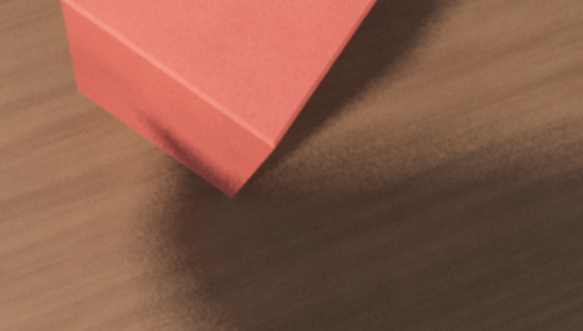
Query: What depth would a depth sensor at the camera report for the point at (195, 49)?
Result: 7 in.
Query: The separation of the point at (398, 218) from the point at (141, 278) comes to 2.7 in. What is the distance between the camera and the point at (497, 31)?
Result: 10.5 in.
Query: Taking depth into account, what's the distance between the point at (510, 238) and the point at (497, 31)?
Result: 2.2 in.
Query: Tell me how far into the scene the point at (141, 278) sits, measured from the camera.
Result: 9.5 in.
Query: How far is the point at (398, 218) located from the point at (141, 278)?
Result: 2.7 in.
